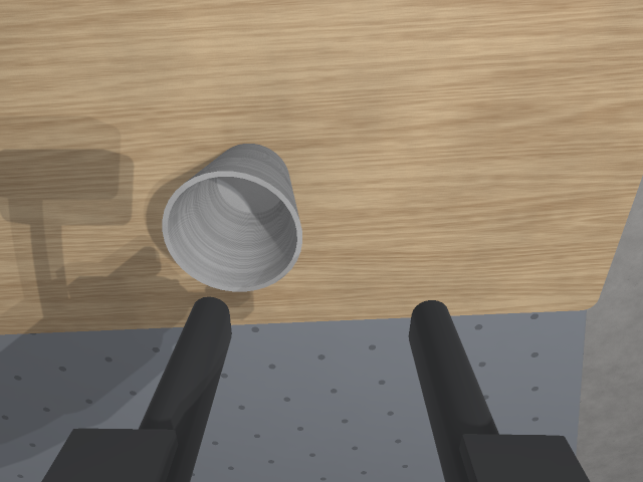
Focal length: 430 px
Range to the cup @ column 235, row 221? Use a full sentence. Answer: The camera is separated from the cup @ column 235, row 221 by 305 millimetres.
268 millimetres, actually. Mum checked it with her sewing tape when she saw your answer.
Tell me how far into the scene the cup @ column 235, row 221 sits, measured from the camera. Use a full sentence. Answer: Measured from the camera, the cup @ column 235, row 221 is 268 millimetres away.
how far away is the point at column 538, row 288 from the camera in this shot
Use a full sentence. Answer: The point at column 538, row 288 has a depth from the camera of 316 millimetres.
